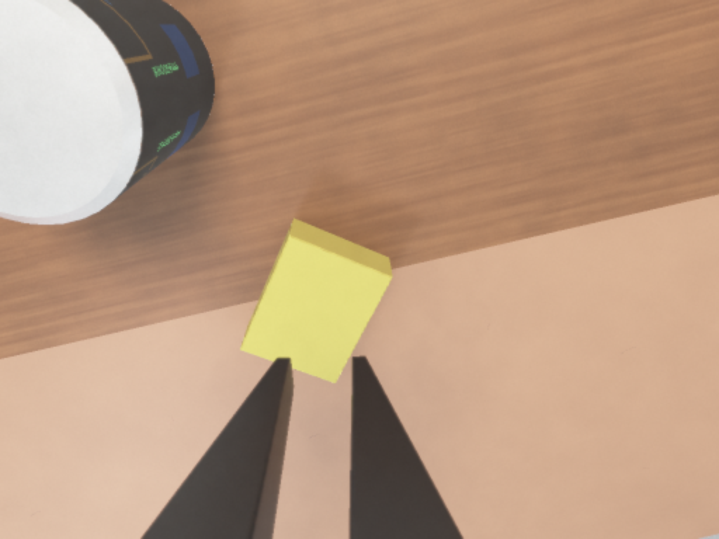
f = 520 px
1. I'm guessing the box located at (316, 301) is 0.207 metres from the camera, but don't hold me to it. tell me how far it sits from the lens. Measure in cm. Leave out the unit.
28
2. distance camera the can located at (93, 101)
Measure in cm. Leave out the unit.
15.4
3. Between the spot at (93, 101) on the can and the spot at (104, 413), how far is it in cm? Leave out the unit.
25.2
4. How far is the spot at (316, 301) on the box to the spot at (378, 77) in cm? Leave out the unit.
11.8
